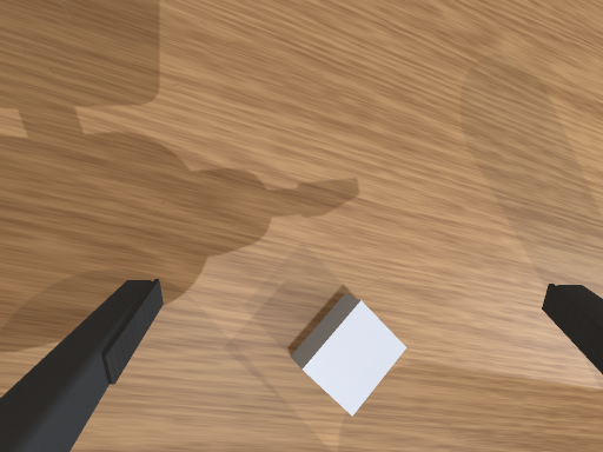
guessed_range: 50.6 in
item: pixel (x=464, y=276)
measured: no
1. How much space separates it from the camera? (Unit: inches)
approx. 8.5 in
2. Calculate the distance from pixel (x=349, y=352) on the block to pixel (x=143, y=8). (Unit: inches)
approx. 6.7 in
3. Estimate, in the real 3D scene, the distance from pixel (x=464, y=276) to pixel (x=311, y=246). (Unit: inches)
approx. 3.5 in
